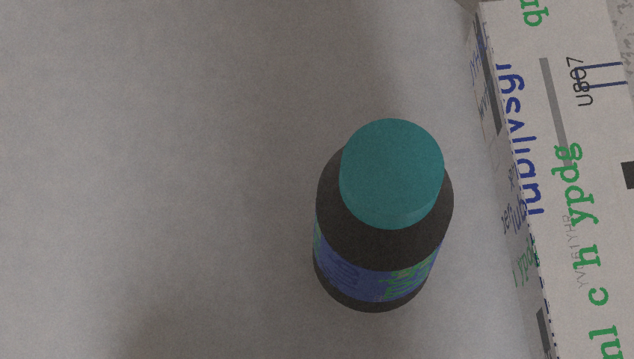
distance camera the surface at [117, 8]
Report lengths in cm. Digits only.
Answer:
46
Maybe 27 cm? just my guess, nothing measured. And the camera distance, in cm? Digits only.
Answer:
46
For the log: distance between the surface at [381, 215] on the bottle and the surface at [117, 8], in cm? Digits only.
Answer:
16.9
